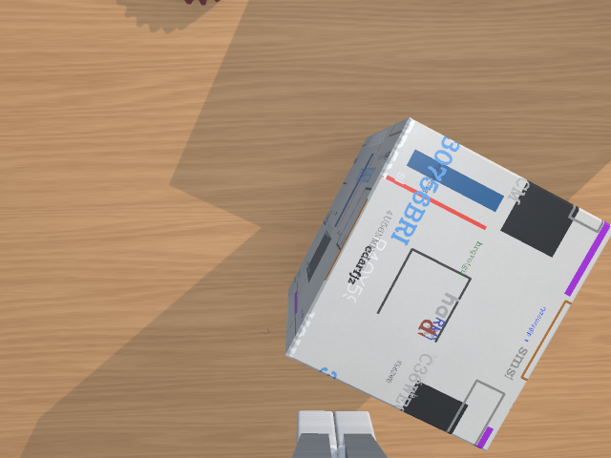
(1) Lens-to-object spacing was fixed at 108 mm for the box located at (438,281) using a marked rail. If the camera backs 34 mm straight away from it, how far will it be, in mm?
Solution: 142
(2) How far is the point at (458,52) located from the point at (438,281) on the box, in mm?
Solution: 93
